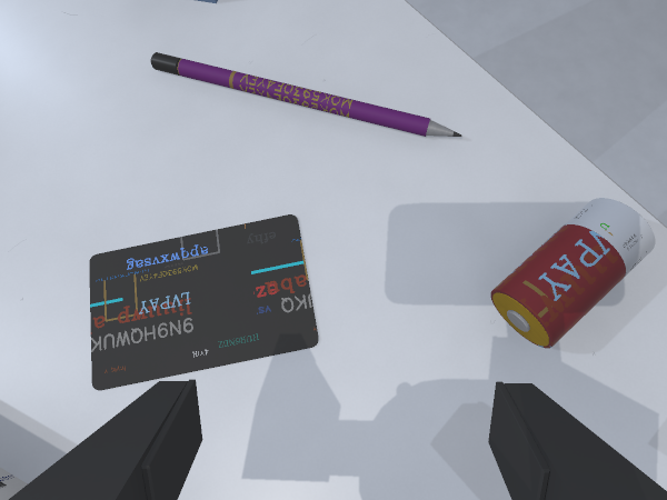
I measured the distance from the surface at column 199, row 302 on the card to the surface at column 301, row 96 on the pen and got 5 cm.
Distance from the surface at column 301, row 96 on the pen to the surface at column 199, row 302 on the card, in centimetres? 5 cm
